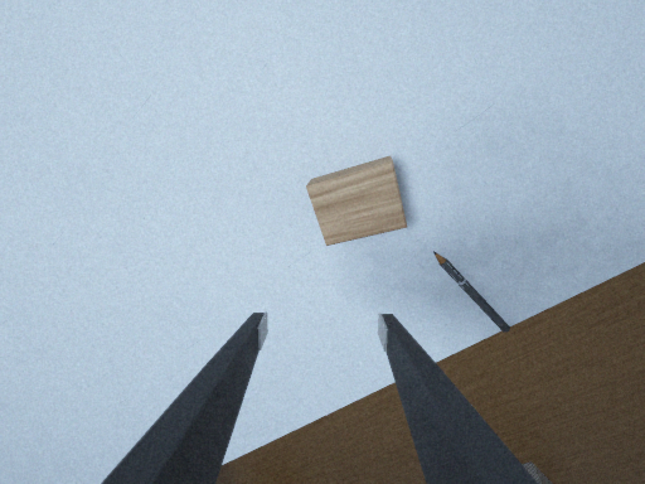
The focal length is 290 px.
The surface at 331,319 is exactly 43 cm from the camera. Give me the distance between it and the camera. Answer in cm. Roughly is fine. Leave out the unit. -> 43
